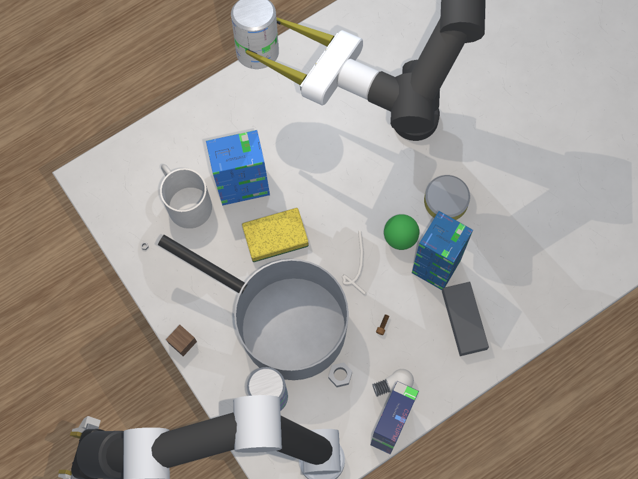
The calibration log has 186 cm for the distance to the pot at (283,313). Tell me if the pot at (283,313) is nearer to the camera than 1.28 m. nope
